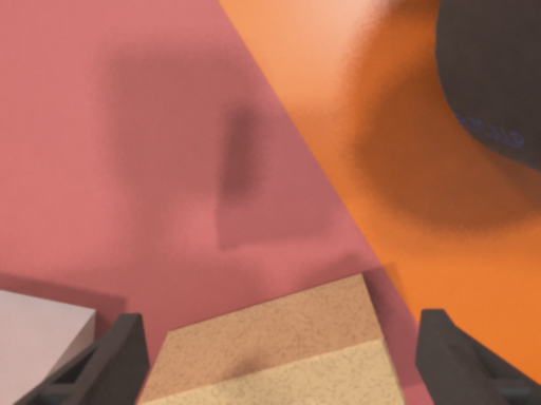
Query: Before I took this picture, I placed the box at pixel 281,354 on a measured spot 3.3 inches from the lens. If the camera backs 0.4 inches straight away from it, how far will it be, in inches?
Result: 3.7 inches.
